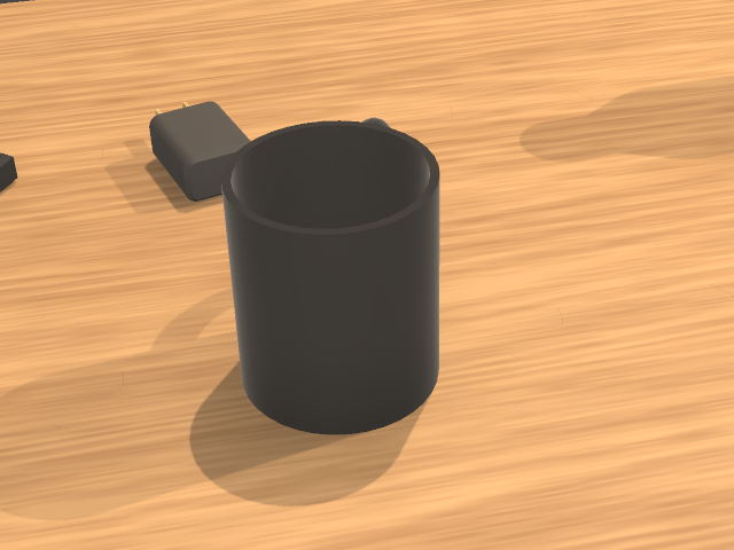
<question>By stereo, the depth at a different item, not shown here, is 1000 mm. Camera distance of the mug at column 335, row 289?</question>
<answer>Roughly 400 mm</answer>
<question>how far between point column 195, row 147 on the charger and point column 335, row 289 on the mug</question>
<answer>Roughly 165 mm</answer>
